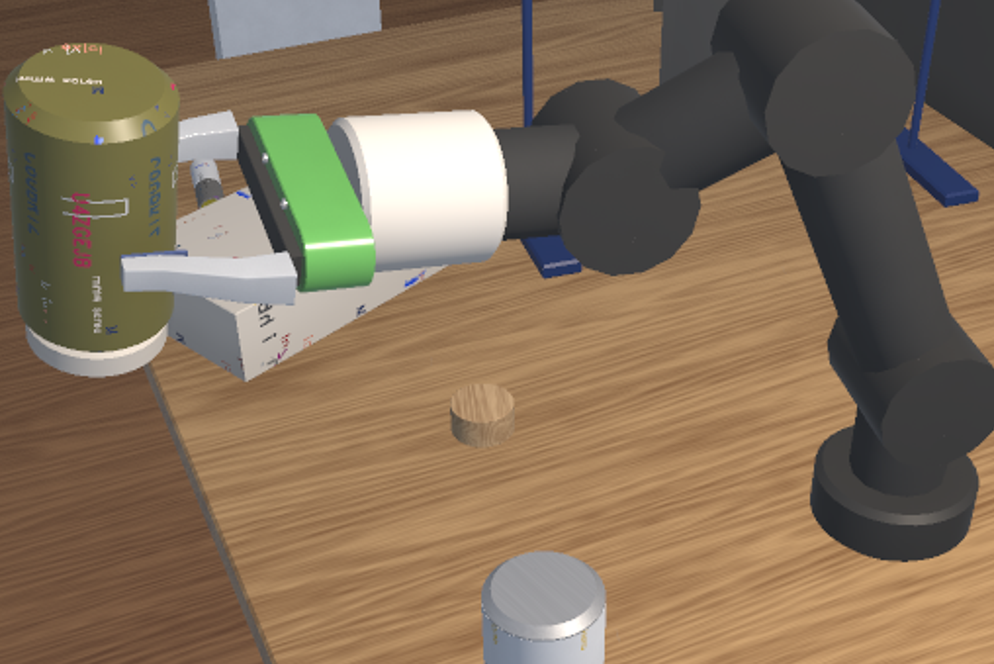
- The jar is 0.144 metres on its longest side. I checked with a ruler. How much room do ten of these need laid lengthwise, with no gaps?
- It works out to 1.44 metres.
